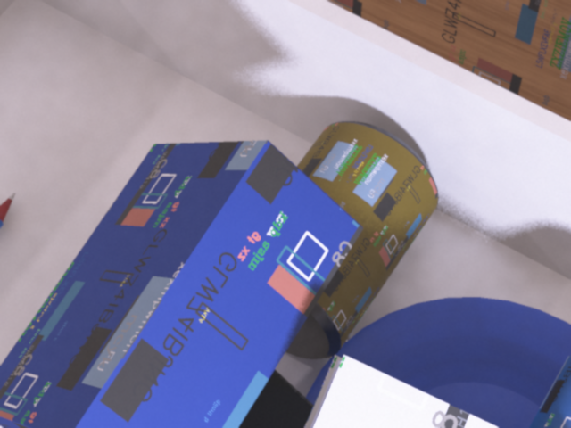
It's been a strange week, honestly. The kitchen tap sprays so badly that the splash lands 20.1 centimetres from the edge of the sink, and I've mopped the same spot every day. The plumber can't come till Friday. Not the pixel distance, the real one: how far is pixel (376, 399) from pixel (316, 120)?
About 25.7 centimetres.
